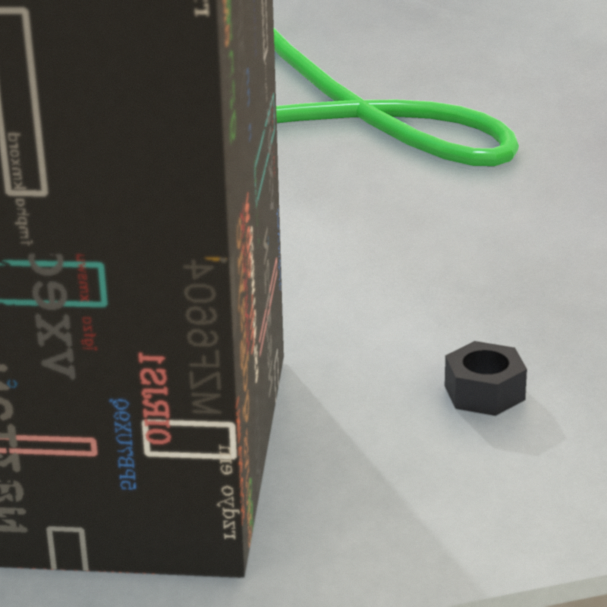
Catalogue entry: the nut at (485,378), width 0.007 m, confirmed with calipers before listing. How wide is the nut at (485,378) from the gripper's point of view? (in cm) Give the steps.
Real size = 0.7 cm (from the question)
Answer: 0.7 cm
